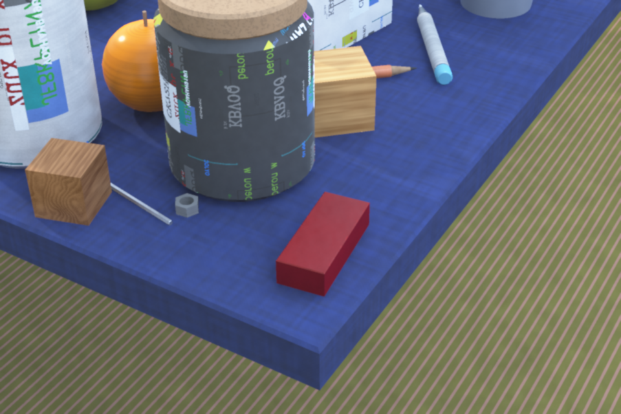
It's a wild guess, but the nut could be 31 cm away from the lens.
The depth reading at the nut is 59 cm.
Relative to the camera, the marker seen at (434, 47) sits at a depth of 73 cm.
